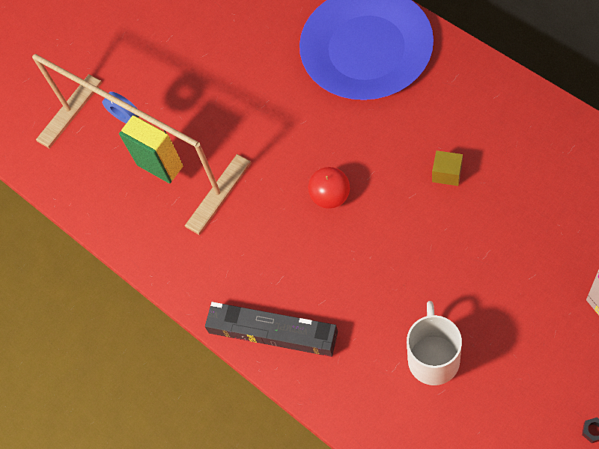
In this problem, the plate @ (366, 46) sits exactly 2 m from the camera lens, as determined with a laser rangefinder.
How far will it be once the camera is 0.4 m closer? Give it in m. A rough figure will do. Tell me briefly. That would be 1.6 m.
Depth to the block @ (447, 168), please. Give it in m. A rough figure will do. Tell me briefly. It's 1.8 m away.
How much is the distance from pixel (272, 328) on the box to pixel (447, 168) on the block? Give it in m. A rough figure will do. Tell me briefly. Straight line: 0.4 m.
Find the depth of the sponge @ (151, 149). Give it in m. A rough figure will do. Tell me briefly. Depth: 1.8 m.
